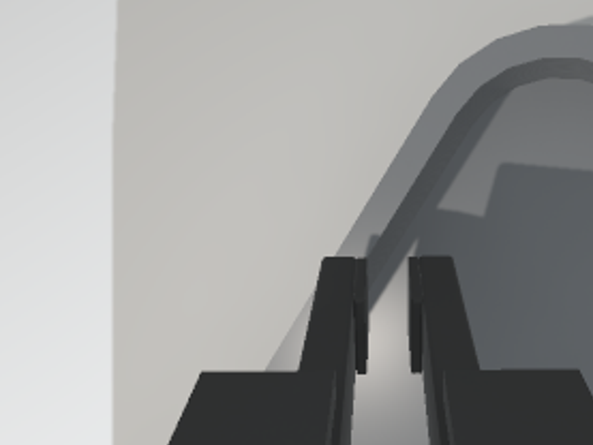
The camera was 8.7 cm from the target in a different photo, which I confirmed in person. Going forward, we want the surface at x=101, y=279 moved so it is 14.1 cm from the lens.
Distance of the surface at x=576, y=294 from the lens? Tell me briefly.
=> Depth: 10.3 cm.
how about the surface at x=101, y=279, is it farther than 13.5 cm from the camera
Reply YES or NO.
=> YES.
